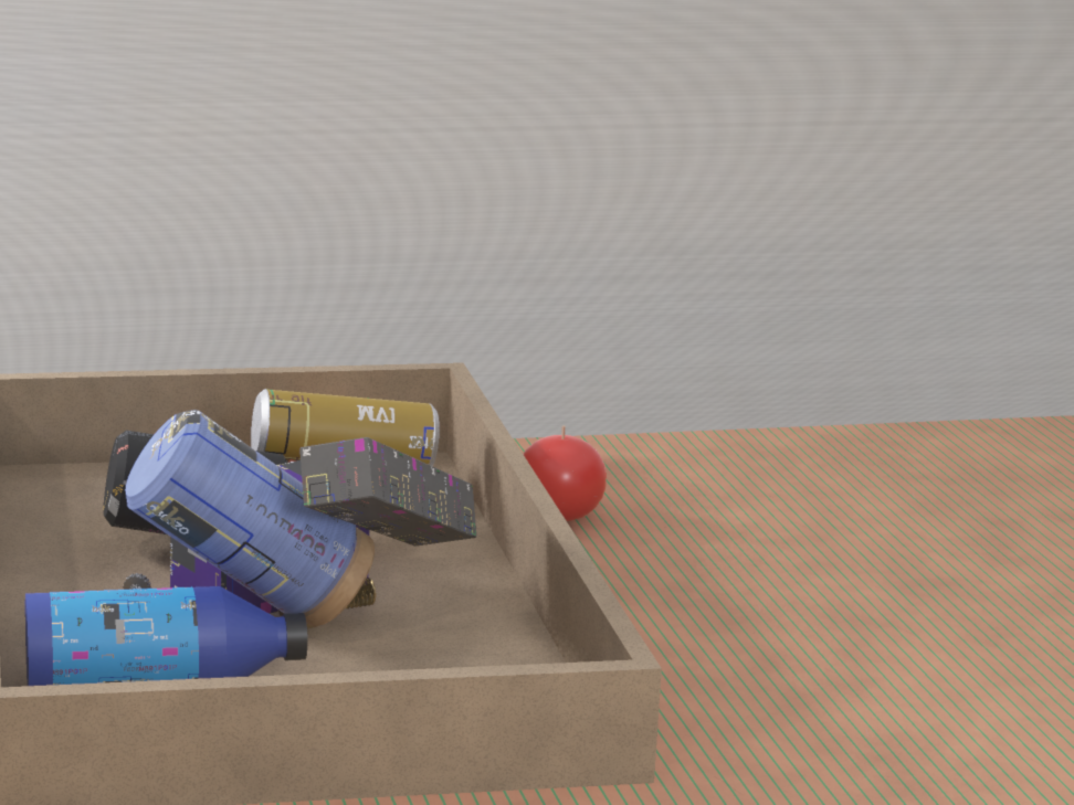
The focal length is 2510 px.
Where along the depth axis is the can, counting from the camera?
1.85 m
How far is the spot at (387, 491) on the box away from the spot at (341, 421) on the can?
0.29 m
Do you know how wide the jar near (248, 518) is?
0.07 m
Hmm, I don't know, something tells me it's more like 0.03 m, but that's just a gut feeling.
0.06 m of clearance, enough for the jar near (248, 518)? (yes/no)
no
